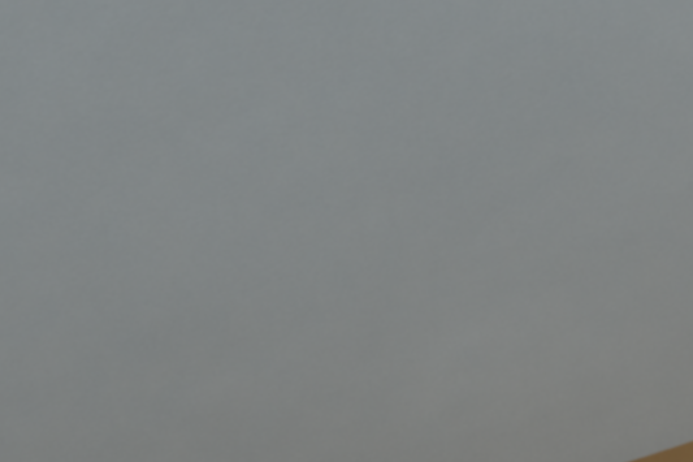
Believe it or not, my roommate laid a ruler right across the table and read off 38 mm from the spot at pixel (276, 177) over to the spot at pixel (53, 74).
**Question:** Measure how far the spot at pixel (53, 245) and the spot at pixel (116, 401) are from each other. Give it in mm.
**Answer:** 44 mm

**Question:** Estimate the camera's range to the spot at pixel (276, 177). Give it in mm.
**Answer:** 235 mm

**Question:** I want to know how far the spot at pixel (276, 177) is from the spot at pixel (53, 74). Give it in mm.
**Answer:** 38 mm

